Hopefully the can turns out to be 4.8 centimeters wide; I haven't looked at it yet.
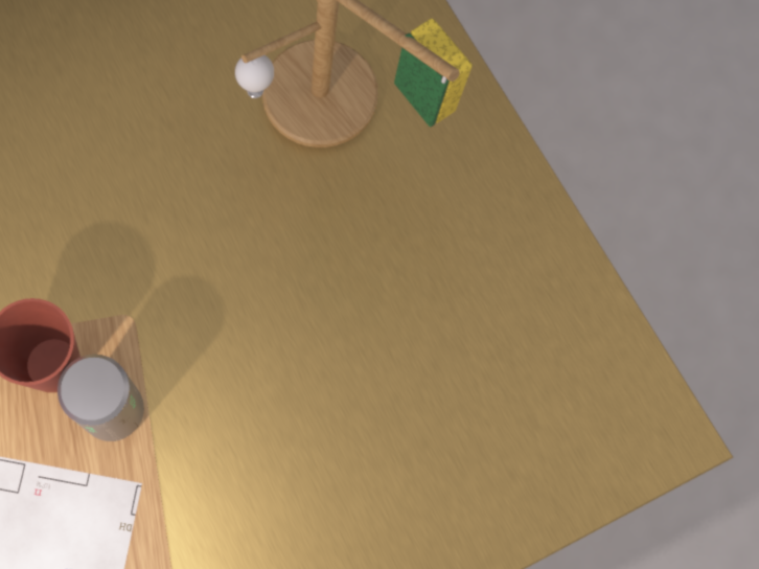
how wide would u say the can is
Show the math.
Depth ≈ 93.9 cm
Opposite edges: (77, 422), (125, 374)
Span in pixels = √((125 − 77)² + (422 − 374)²) = 68 px
Focal length ≈ 1030 px
Physical span = depth × span in pixels / focal length = 93.9 × 68 / 1030 = 6.2 cm
